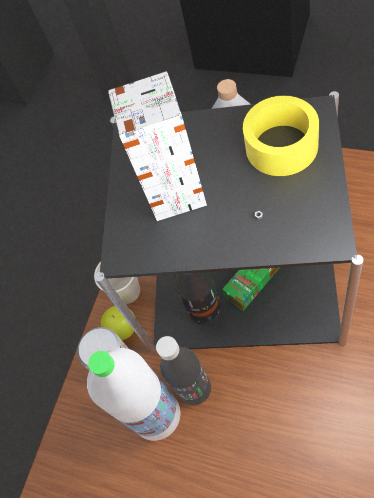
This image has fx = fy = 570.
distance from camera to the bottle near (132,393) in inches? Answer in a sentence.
It's about 29.7 inches away.

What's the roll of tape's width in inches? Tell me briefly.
About 3.8 inches.

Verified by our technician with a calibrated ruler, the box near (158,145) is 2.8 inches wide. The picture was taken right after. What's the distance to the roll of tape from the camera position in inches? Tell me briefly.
31.6 inches.

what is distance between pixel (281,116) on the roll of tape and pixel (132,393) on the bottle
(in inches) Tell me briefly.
17.1 inches

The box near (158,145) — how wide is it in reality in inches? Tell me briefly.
2.8 inches wide.

